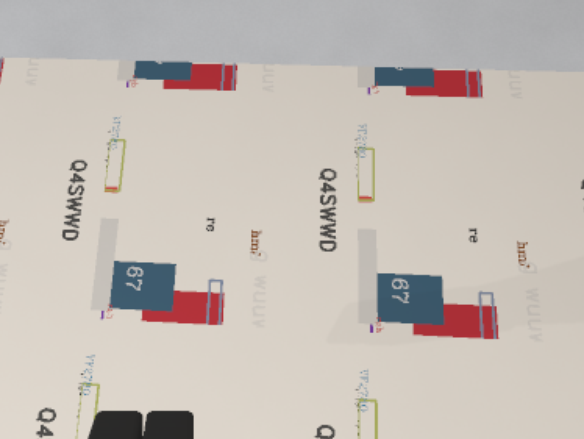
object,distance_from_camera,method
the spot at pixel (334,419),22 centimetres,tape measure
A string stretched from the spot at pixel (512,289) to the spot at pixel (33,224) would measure 18 centimetres.
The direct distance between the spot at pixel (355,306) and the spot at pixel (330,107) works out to 8 centimetres.
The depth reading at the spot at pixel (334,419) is 22 centimetres.
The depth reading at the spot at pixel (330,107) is 27 centimetres.
